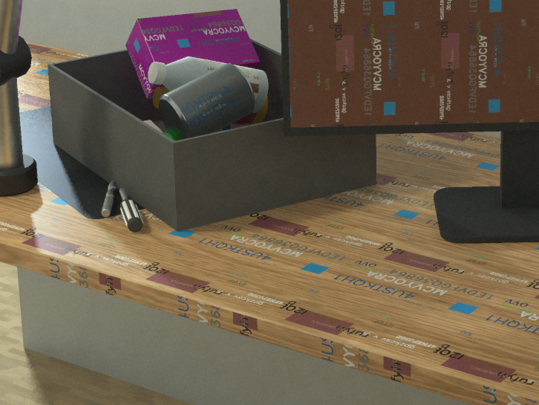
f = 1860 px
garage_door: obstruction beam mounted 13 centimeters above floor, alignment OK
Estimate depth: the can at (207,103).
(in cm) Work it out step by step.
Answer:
Actual size ≈ 12.4 cm
Edges: (165, 124), (249, 83)
Apparent size = sqrt((249 - 165)^2 + (124 - 83)^2) = 93 px
Distance from the camera = focal length * actual size / apparent size = 1860 * 12.4 / 93 = 248.0 cm
